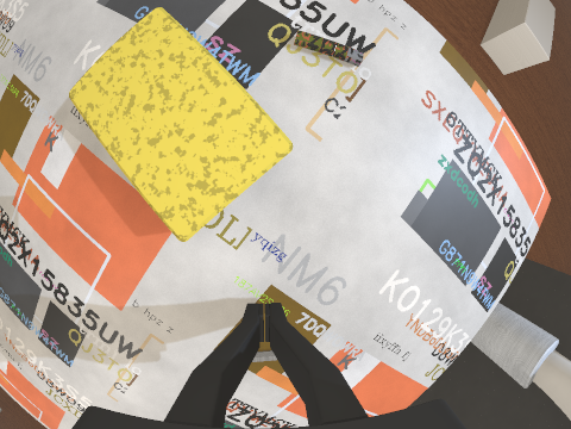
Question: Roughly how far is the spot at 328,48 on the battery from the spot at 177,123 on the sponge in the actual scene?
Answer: 0.103 m

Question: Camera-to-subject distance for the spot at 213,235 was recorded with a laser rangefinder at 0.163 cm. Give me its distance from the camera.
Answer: Roughly 0.163 m. The 0.163 cm figure must have the wrong number or unit.

